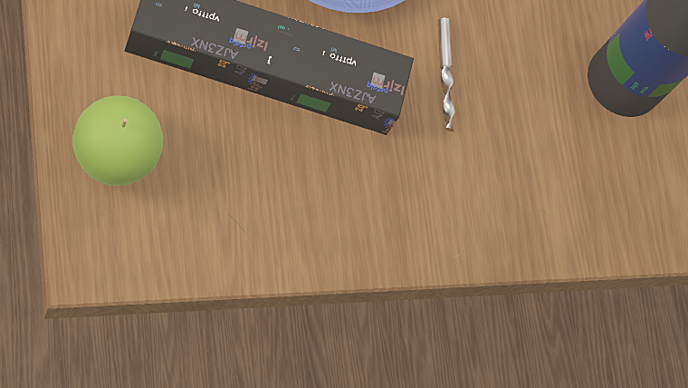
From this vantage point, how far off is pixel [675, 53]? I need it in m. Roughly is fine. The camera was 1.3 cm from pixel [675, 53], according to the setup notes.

That 1.3 cm doesn't fit this picture. I'd estimate 1.3 meters.

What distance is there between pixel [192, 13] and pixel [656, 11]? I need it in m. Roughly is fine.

roughly 0.3 meters

